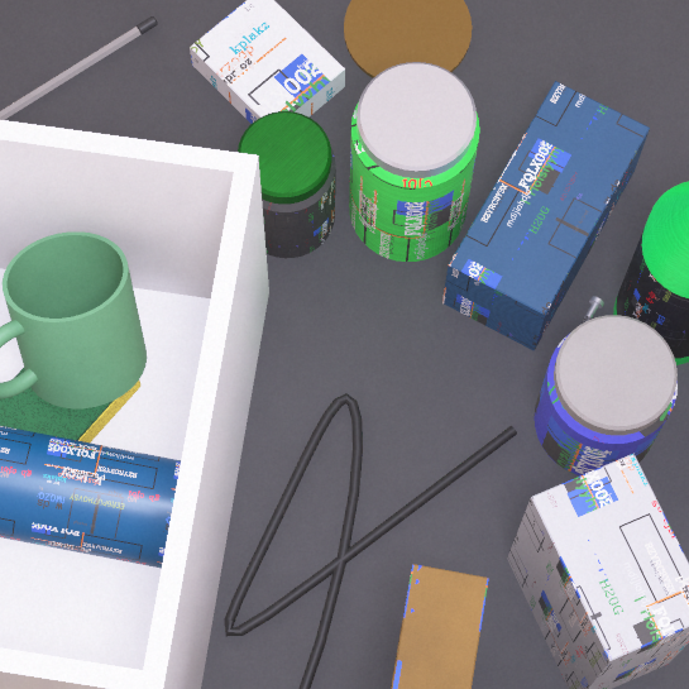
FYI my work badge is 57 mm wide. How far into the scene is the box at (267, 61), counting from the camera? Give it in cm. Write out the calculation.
Physical size ≈ 8.8 cm
Edges: (222, 20), (313, 111)
Size in pixels = √((313 − 222)² + (111 − 20)²) = 129 px
Focal length ≈ 2010 px
Distance from the camera = focal length × physical size / size in pixels = 2010 × 8.8 / 129 = 137.1 cm
